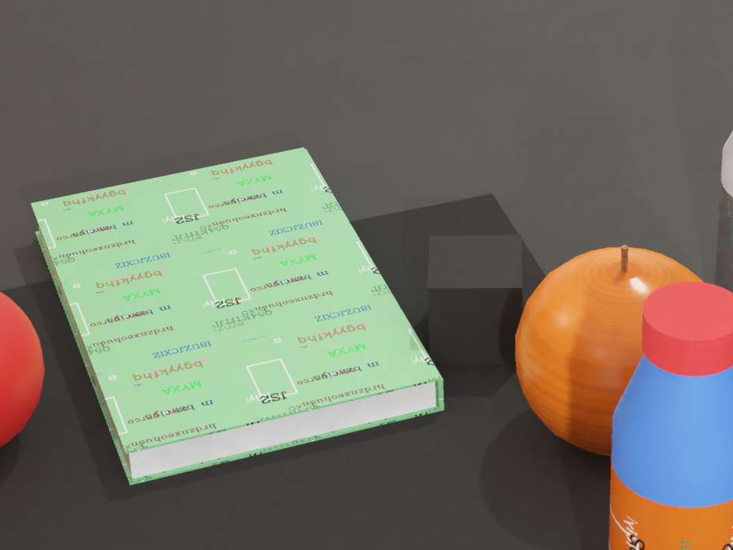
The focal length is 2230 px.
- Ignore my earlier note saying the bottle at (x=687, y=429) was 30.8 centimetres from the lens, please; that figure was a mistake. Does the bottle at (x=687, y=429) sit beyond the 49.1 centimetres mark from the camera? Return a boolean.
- true
